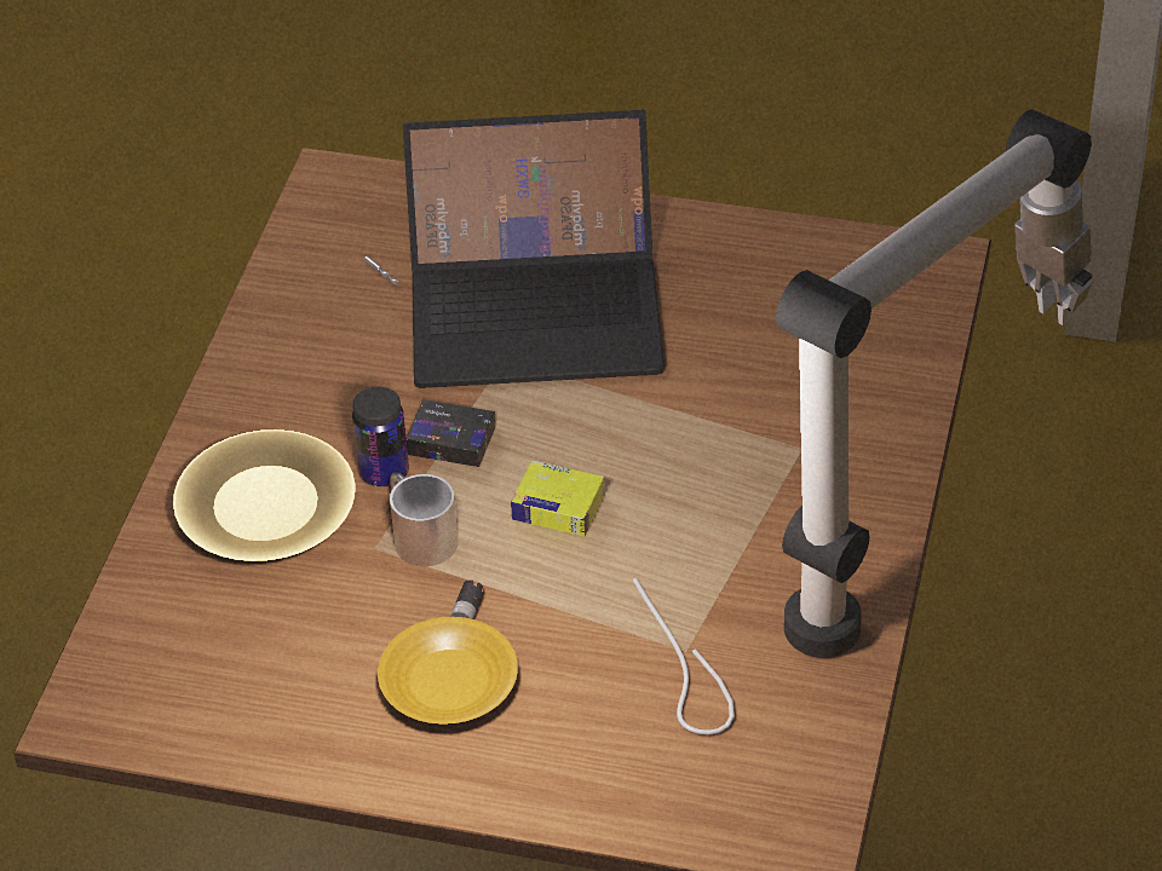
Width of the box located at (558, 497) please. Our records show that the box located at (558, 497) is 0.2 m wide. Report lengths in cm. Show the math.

Physical span = 20.0 cm (from the question)
No estimate is needed, so the answer is 20.0 cm.
